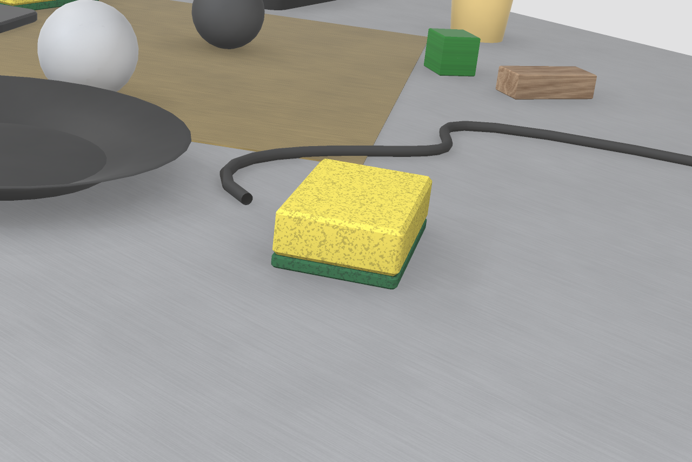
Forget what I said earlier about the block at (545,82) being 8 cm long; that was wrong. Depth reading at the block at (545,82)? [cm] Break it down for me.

True size ≈ 7.7 cm
Edges: (496, 82), (595, 83)
Size in the image = √((595 - 496)² + (83 - 82)²) = 99 px
Focal length ≈ 1200 px
Depth = focal length × true size / size in the image = 1200 × 7.7 / 99 = 93.3 cm
